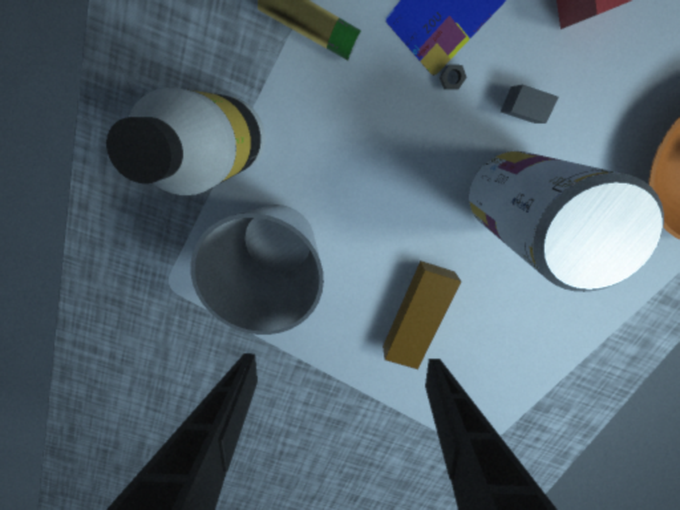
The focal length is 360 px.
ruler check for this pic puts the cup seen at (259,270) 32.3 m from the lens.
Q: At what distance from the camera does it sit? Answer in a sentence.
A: It looks closer to 32.3 centimetres, so I'd double-check that 32.3 m.
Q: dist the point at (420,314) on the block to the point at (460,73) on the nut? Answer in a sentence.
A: The distance is about 19.4 centimetres.
